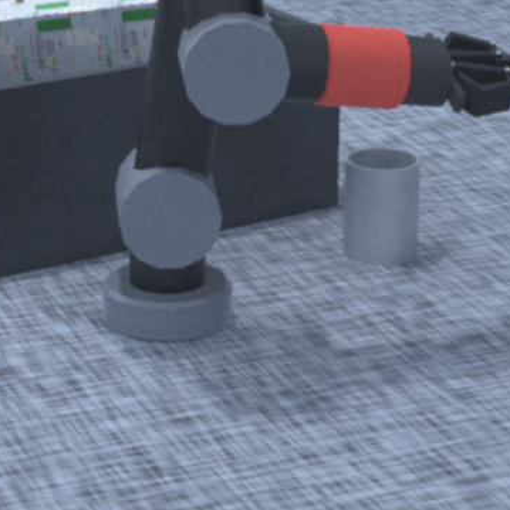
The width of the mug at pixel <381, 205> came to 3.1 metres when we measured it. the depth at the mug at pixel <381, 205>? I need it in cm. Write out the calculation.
3.1 metres can't be right, so I'll go by the picture.
True size ≈ 6.5 cm
Edge pixels: (345, 205), (418, 206)
Apparent size = √((418 - 345)² + (206 - 205)²) = 73 px
Focal length ≈ 2290 px
Depth = focal length × true size / apparent size = 2290 × 6.5 / 73 = 203.9 cm
